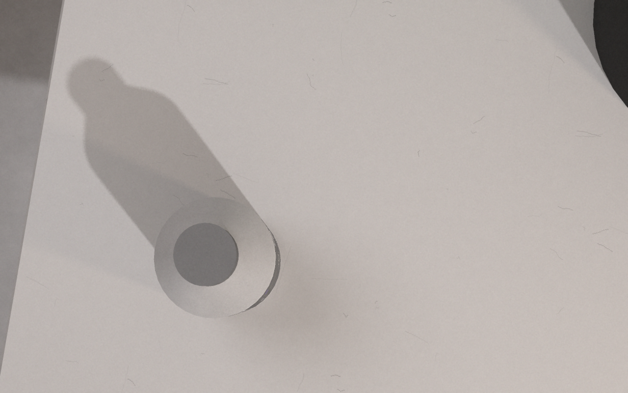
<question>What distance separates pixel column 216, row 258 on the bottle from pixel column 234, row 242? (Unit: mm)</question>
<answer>11 mm</answer>
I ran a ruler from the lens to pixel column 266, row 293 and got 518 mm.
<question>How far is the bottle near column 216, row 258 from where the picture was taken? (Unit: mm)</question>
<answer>446 mm</answer>
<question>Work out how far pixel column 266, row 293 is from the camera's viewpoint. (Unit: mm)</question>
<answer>518 mm</answer>
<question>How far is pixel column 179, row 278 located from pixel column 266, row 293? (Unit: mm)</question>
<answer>65 mm</answer>
